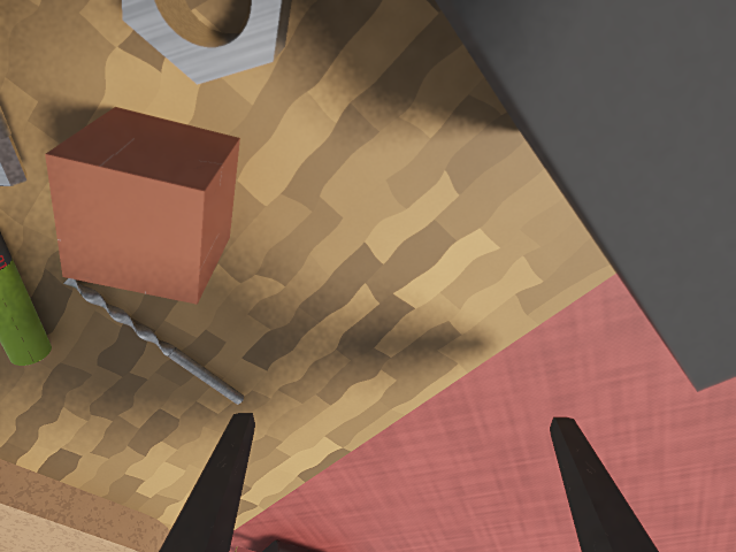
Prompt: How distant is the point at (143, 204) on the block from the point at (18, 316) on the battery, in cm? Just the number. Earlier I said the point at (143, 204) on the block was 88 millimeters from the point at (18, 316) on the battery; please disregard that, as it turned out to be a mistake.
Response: 7.1

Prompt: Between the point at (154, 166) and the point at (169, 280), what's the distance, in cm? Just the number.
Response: 2.3

